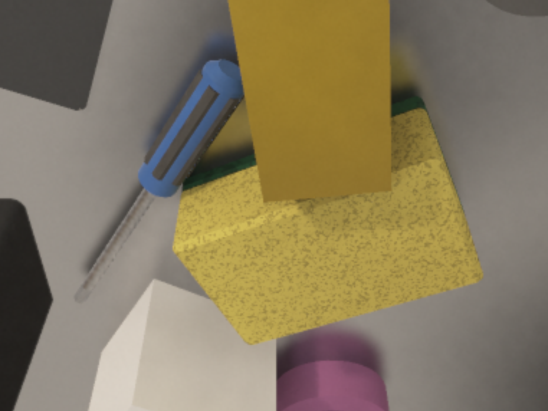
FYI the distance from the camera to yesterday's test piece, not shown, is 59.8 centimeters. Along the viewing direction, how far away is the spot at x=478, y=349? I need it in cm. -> Approximately 32.1 centimeters.
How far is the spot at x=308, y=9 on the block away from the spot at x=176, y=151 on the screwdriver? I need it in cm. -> Approximately 8.3 centimeters.
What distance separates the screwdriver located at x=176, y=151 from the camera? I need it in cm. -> Approximately 22.2 centimeters.
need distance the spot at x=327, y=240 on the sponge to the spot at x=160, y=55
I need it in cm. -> Approximately 8 centimeters.
